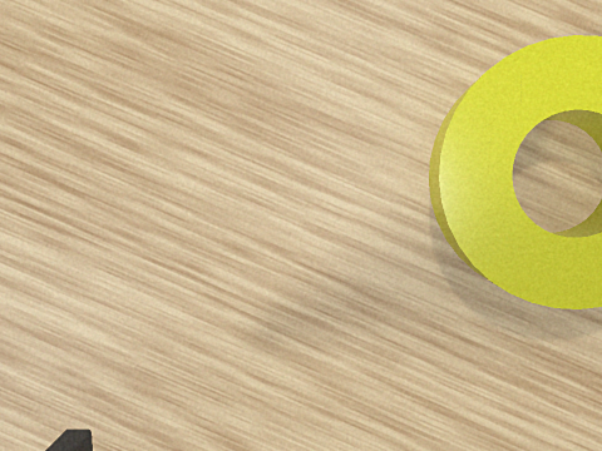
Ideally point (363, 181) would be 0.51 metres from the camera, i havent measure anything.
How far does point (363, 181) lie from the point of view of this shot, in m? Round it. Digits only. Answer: 0.16
